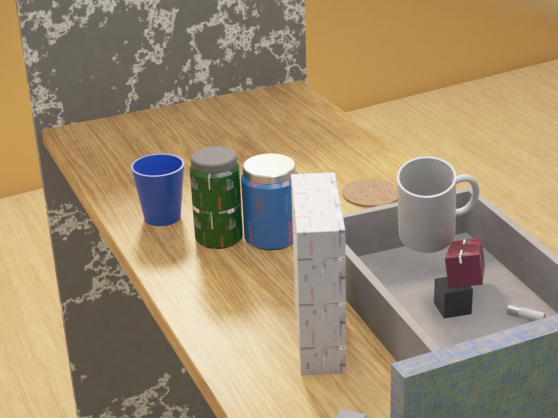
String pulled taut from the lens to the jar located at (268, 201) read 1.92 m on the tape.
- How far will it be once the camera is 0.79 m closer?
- 1.13 m
